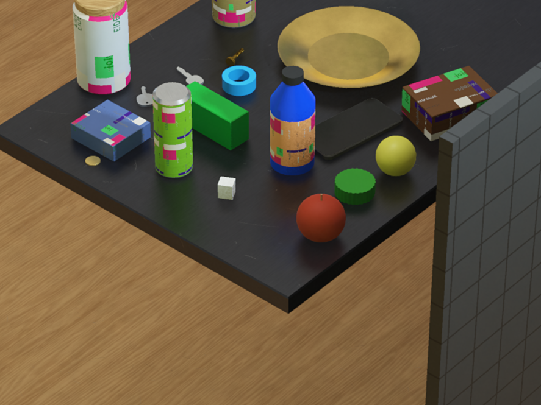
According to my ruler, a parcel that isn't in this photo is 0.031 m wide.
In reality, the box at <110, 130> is 0.09 m wide.
